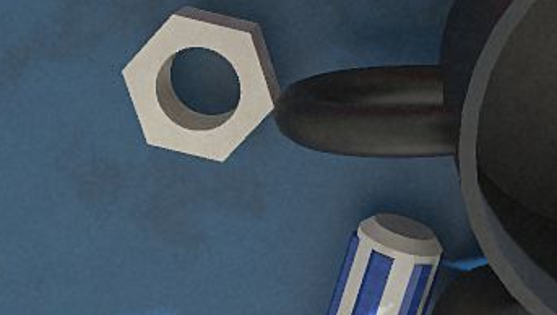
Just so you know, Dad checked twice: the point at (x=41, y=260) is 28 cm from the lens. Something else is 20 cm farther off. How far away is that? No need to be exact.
48 cm
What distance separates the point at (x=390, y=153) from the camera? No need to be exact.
19 cm
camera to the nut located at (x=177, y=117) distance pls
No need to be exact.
25 cm
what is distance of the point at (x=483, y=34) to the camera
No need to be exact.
18 cm
